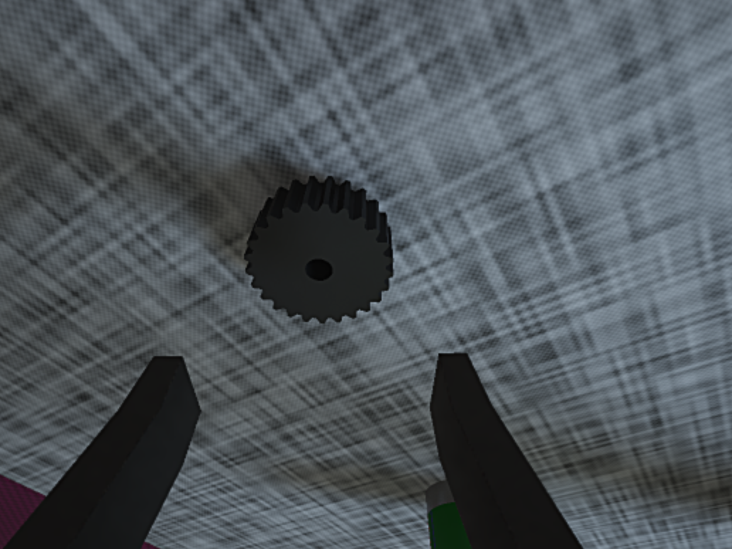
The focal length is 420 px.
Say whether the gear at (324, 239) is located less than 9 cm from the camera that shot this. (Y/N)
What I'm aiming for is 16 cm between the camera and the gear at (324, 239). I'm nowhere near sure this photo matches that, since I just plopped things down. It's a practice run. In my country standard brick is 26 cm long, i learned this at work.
N

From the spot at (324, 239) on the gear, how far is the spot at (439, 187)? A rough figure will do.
approximately 5 cm

